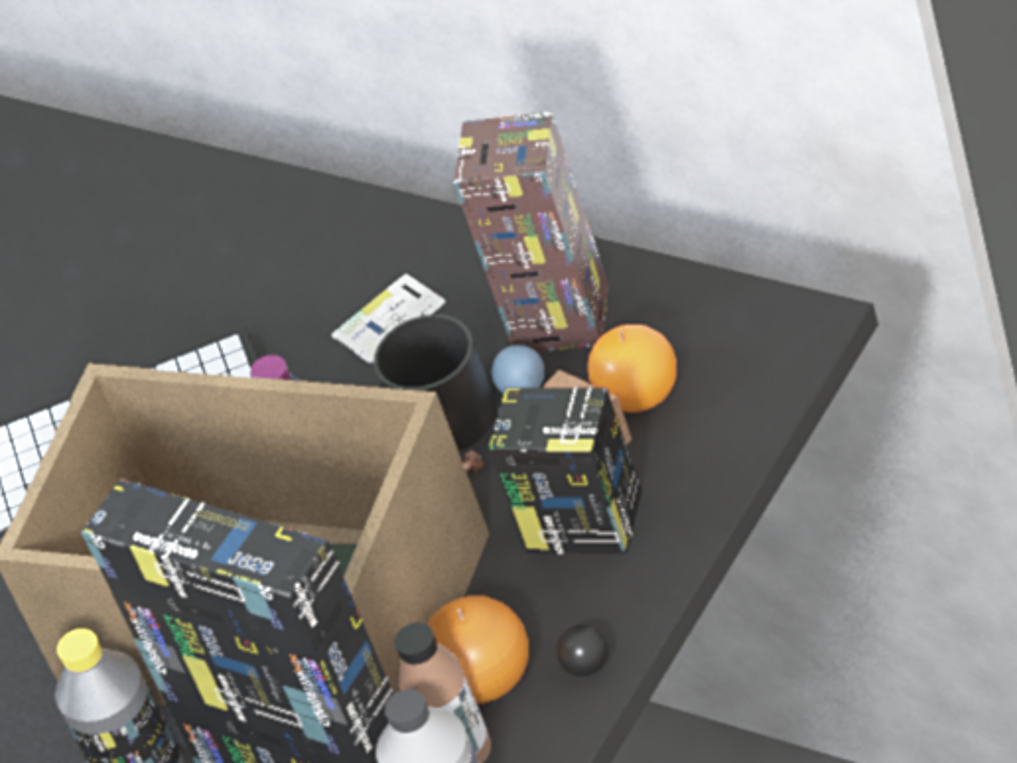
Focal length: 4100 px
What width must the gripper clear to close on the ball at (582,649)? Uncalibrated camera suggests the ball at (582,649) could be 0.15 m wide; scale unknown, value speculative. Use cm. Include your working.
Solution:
Depth ≈ 312.5 cm
Edge pixels: (556, 650), (606, 650)
Apparent size = 606 - 556 = 50 px
True size = depth × apparent size / focal length = 312.5 × 50 / 4100 = 3.8 cm
